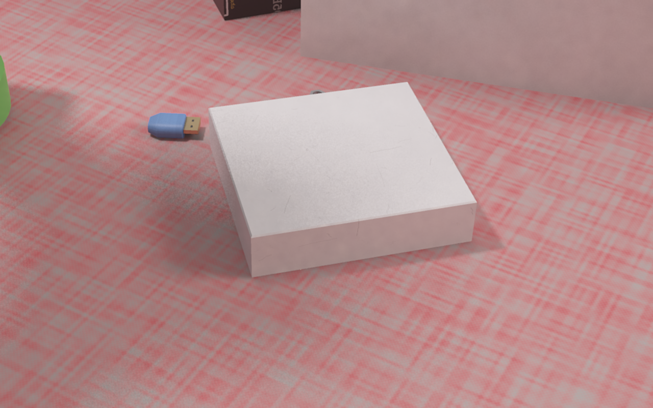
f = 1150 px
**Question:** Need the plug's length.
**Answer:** 3.1 cm

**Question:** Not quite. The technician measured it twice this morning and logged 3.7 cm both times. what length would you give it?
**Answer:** 3.7 cm

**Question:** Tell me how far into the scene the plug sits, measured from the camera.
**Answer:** 82.5 cm

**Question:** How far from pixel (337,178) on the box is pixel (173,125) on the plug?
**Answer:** 14.8 cm

